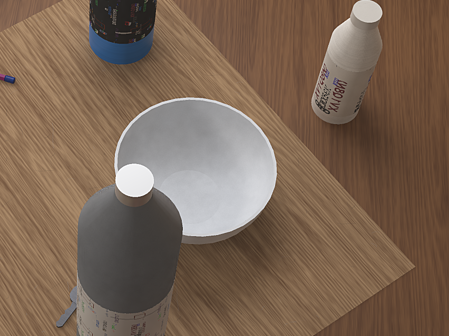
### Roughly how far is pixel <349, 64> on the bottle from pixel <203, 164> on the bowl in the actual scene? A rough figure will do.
~19cm.

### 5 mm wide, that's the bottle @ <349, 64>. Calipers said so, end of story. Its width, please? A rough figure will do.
5 mm can't be right. It looks like about 5cm.

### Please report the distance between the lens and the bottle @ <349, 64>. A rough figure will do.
~120cm.

